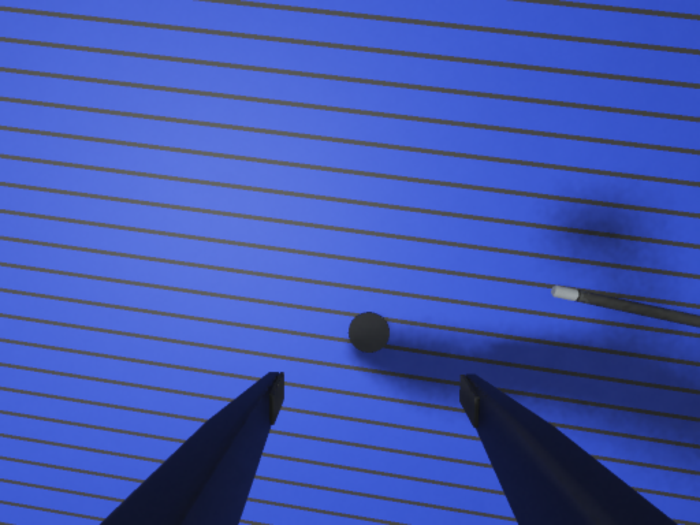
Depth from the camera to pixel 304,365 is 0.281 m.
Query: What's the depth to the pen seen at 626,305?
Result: roughly 0.253 m
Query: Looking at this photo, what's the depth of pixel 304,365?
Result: 0.281 m
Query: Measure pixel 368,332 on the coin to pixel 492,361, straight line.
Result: roughly 0.091 m
